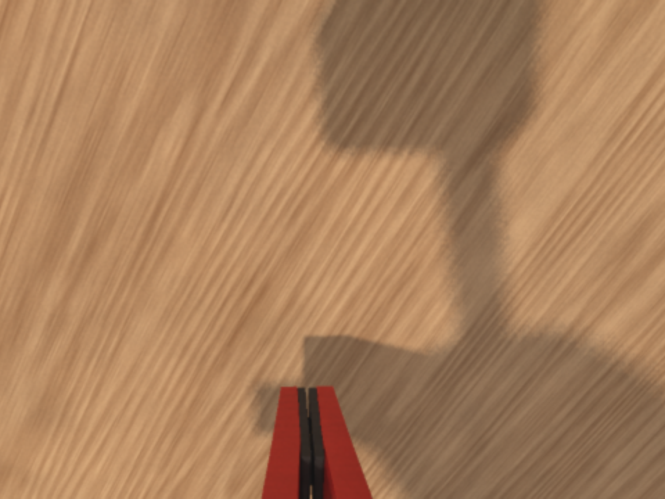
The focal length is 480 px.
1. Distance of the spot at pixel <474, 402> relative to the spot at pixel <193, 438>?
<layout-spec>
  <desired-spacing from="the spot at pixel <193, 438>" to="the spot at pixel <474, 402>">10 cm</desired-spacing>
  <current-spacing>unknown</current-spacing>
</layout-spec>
9 cm
